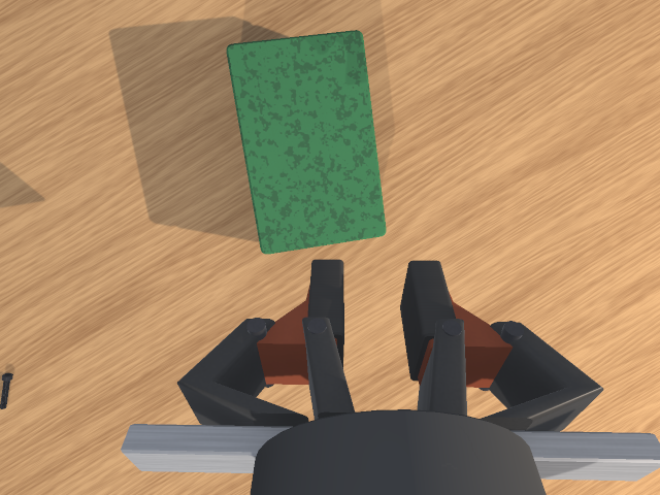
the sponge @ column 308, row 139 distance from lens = 17.4 centimeters
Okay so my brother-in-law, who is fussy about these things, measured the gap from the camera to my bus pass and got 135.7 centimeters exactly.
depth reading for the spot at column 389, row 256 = 22.4 centimeters
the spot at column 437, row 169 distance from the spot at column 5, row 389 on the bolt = 27.1 centimeters
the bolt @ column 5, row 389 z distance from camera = 20.8 centimeters
